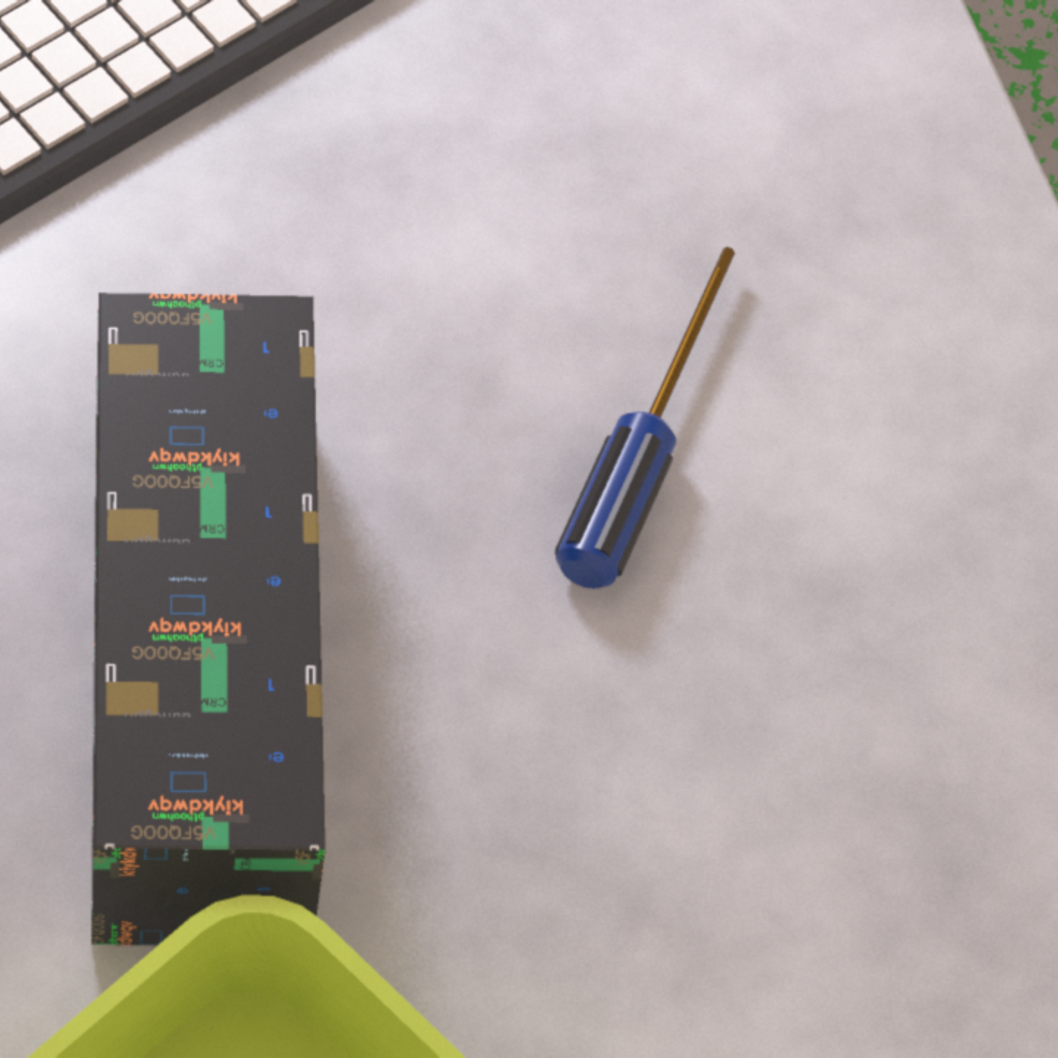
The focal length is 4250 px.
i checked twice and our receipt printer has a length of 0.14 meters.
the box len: 0.21 meters
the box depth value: 1.34 meters
